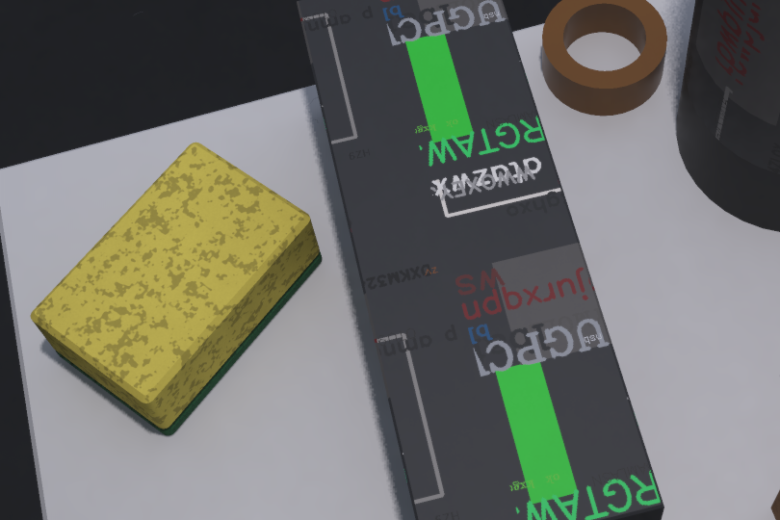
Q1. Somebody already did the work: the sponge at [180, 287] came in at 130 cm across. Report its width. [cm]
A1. 130 cm can't be right. It looks like about 6.4 cm.

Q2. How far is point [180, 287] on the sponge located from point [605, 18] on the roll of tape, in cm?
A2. Approximately 20 cm.

